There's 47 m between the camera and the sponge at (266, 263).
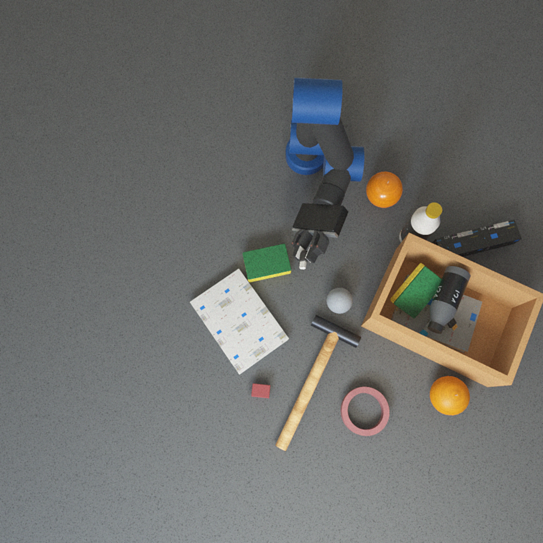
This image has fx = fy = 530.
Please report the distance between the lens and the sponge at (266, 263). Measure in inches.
It looks closer to 46.9 in, so I'd double-check that 47 m.
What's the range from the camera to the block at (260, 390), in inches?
I'd estimate 44.5 in.
